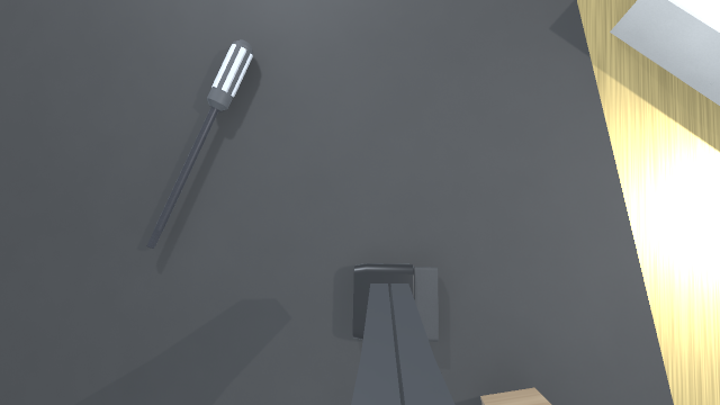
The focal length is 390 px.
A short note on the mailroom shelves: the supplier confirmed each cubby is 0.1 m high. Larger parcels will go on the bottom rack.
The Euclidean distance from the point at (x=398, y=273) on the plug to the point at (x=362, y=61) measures 0.118 m.
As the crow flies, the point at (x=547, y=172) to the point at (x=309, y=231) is 0.125 m.
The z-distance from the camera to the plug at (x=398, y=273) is 0.189 m.
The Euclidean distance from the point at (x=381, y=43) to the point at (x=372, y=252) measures 0.116 m.
